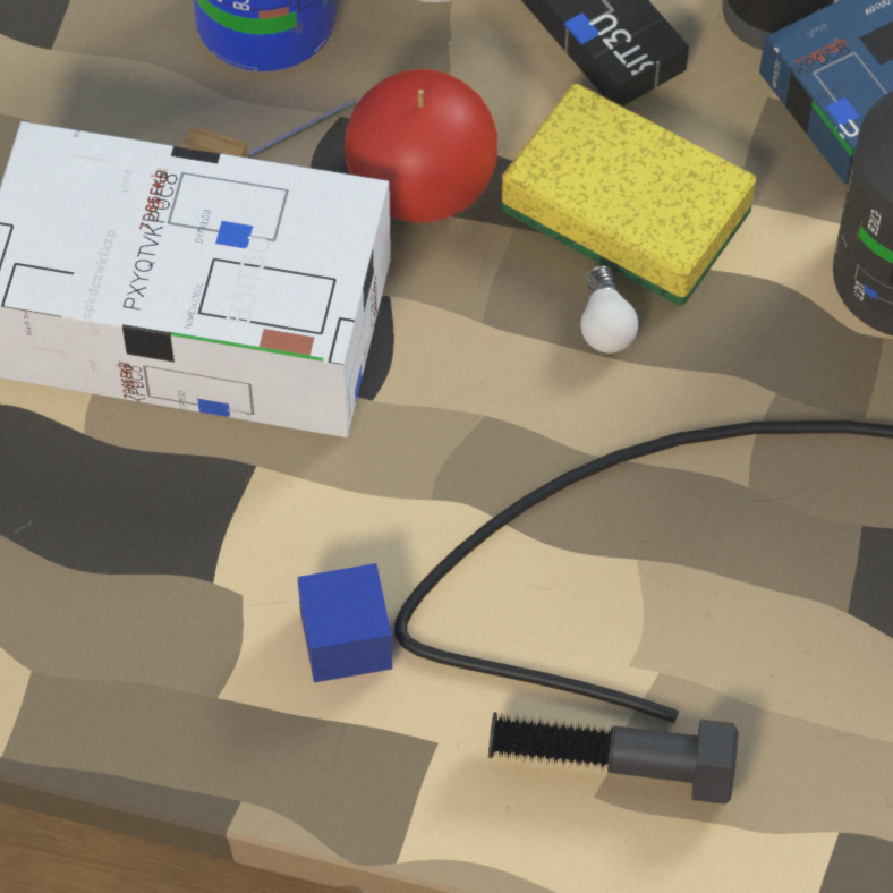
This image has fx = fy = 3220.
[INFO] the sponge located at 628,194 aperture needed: 7 cm
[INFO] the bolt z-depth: 130 cm
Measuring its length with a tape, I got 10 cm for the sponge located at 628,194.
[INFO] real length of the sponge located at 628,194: 10 cm
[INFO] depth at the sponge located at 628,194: 143 cm
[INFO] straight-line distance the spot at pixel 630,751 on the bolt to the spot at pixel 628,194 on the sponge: 27 cm
